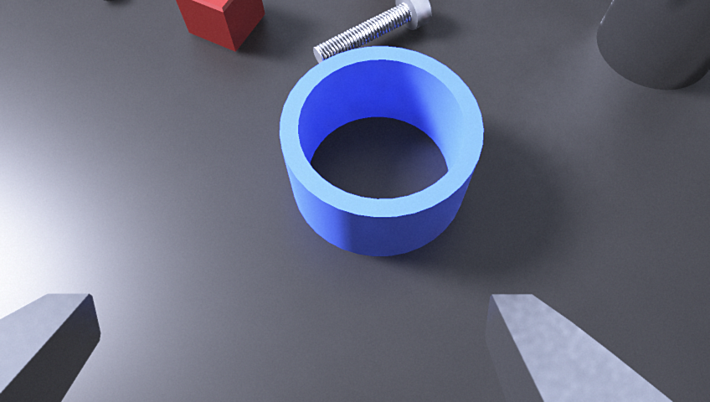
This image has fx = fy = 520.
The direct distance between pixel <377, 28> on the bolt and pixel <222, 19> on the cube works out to 0.089 m.
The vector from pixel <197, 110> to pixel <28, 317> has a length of 0.231 m.
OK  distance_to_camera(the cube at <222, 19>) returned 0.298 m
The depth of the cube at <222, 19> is 0.298 m.
